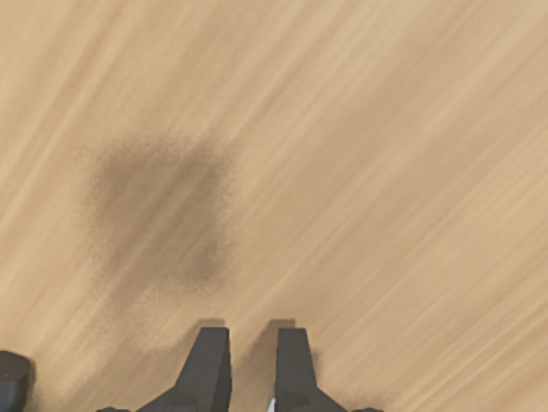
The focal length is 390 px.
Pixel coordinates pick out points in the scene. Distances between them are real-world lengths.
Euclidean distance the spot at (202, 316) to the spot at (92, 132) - 61 millimeters
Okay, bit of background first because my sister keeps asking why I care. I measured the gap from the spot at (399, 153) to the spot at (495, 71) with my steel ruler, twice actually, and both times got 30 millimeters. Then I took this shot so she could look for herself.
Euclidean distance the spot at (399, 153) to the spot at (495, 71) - 30 millimeters
